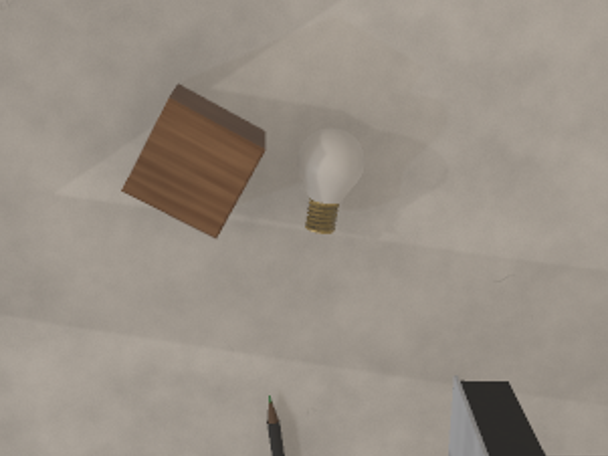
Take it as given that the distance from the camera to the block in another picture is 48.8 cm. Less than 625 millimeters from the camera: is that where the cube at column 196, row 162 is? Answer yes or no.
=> Yes
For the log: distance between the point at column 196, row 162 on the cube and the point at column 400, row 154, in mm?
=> Approx. 120 millimeters
